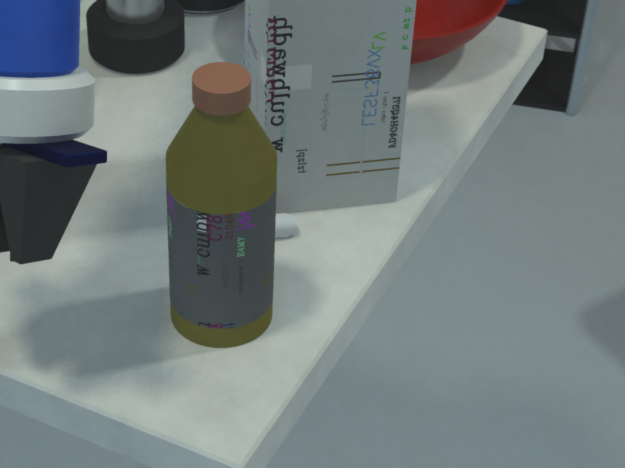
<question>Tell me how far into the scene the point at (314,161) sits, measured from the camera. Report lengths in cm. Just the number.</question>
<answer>83.8</answer>
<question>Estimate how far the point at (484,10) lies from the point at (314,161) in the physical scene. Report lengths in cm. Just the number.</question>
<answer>25.4</answer>
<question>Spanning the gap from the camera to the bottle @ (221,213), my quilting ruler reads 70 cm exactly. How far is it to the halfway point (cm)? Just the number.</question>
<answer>35</answer>
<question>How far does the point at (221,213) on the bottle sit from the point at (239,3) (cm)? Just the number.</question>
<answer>39.4</answer>
